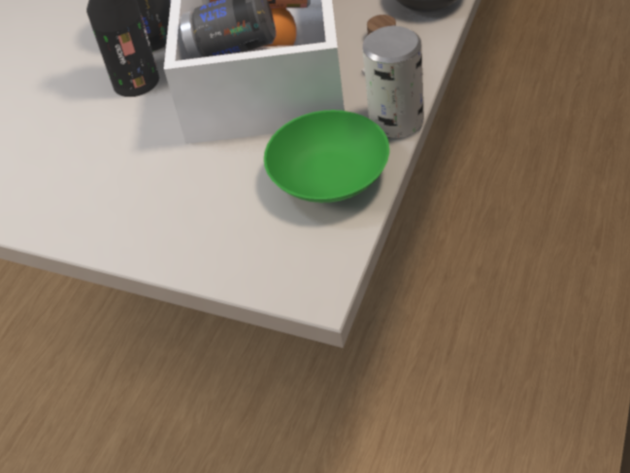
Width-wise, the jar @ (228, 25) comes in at 63mm.
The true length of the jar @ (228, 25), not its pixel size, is 109mm.
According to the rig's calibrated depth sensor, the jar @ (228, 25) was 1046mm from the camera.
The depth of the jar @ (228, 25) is 1046mm.
